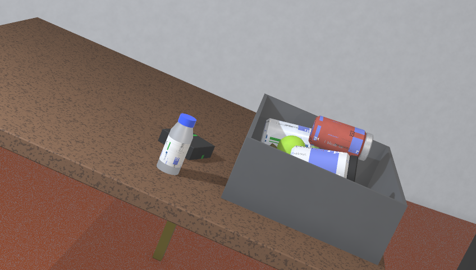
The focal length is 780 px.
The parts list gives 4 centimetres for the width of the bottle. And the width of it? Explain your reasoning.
True span = 4.0 cm (from the question)
So the width is 4.0 cm.
